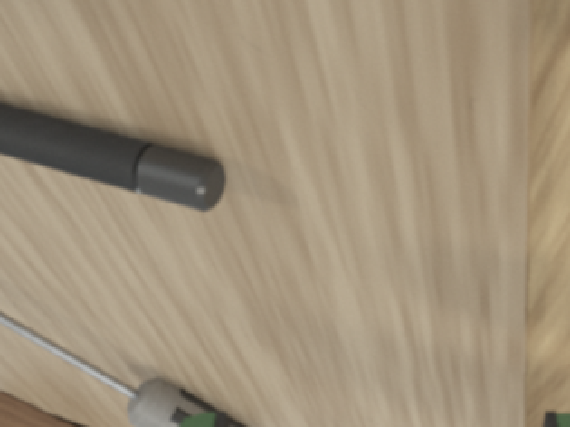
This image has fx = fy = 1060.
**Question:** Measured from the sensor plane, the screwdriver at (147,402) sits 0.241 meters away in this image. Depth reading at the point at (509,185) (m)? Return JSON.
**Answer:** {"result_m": 0.121}

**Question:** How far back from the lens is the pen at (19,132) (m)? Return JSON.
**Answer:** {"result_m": 0.152}

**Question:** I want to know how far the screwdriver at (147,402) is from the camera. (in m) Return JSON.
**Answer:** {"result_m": 0.241}

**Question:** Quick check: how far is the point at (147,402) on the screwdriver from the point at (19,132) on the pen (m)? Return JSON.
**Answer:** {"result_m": 0.104}

